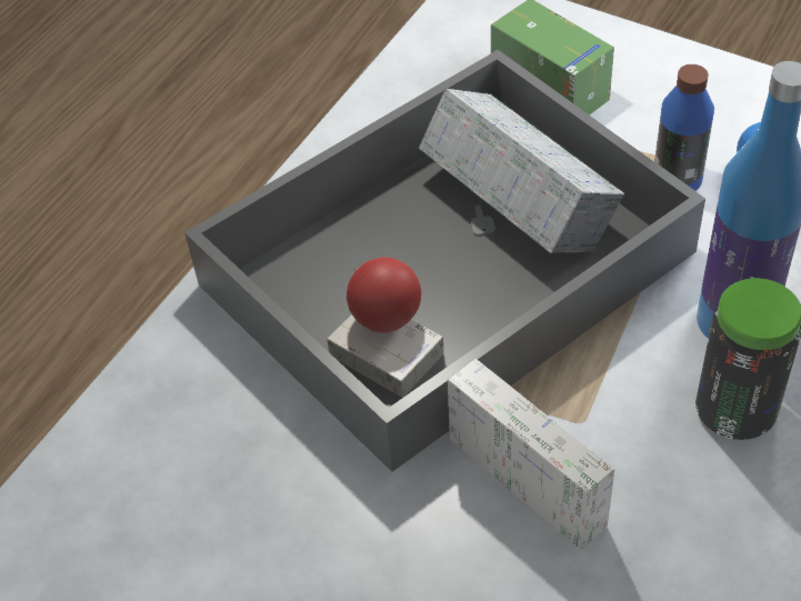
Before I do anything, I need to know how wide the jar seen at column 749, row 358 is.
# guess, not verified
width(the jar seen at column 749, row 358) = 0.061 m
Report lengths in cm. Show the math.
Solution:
Depth ≈ 114.4 cm
Edges: (707, 346), (790, 371)
Size in the image = √((790 - 707)² + (371 - 346)²) = 87 px
Focal length ≈ 1340 px
Real size = depth × size in the image / focal length = 114.4 × 87 / 1340 = 7.4 cm
